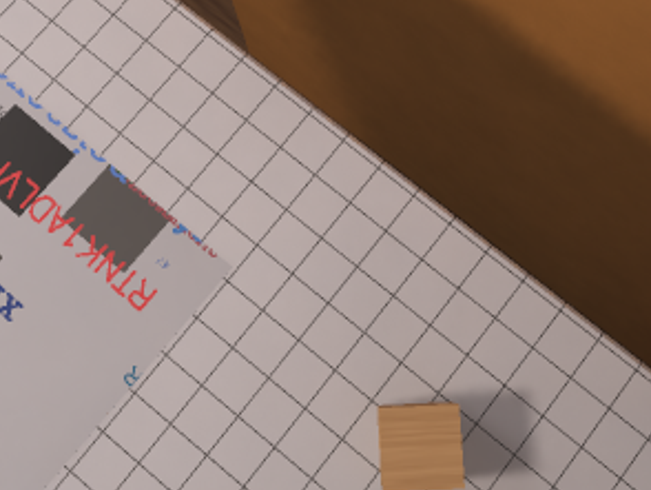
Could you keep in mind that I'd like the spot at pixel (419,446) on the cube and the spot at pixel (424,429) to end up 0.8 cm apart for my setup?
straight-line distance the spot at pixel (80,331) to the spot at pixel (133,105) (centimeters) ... 10.5
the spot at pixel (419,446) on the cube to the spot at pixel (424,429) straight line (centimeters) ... 0.7
